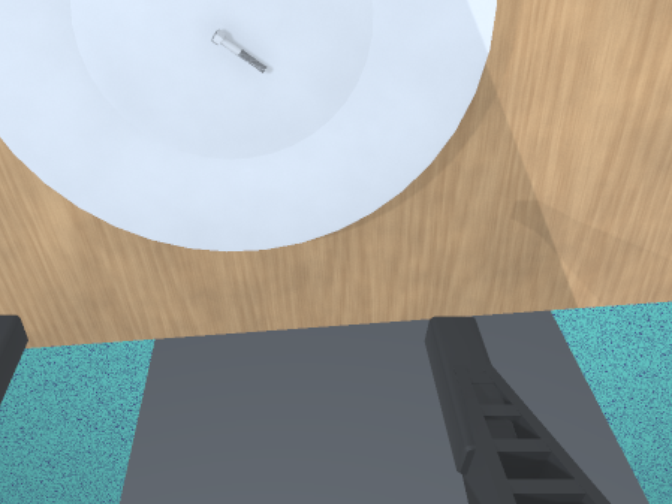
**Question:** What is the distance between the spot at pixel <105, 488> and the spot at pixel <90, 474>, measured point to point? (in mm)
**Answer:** 95 mm

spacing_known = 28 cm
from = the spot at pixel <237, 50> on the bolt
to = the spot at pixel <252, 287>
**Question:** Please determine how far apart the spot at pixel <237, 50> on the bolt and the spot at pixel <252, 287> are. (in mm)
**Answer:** 280 mm

